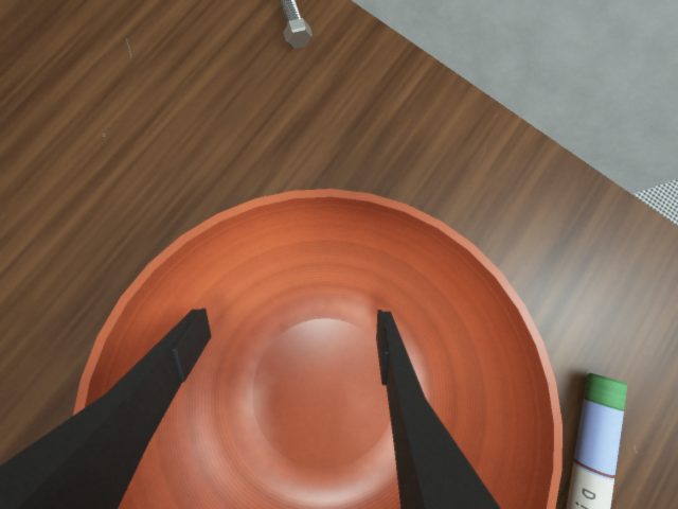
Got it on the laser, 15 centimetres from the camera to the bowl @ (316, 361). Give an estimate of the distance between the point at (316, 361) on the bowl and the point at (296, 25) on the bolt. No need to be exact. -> The 3D distance between the point at (316, 361) on the bowl and the point at (296, 25) on the bolt comes to 16 centimetres.
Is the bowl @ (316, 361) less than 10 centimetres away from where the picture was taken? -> no
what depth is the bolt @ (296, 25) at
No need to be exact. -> The distance from the camera to the bolt @ (296, 25) is 16 centimetres.
